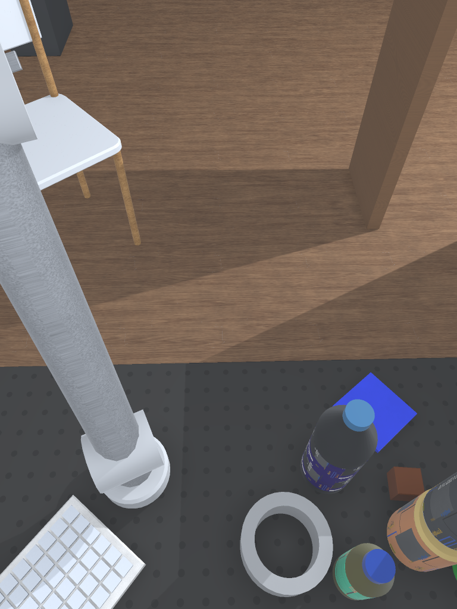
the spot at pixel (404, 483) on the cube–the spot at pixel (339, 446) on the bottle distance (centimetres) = 16.2
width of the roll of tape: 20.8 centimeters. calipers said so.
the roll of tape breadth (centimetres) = 20.8
